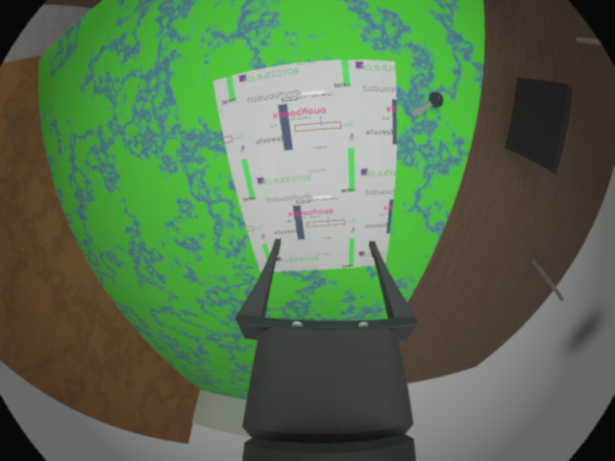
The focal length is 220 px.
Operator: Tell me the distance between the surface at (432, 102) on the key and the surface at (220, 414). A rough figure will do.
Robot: roughly 1.63 m
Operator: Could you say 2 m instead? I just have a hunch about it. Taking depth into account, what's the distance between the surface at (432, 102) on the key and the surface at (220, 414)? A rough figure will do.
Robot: roughly 1.63 m
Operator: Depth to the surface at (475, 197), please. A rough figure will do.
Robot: roughly 1.19 m
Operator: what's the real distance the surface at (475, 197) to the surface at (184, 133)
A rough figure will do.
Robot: roughly 1.65 m
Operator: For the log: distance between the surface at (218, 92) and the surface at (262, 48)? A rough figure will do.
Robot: roughly 0.07 m
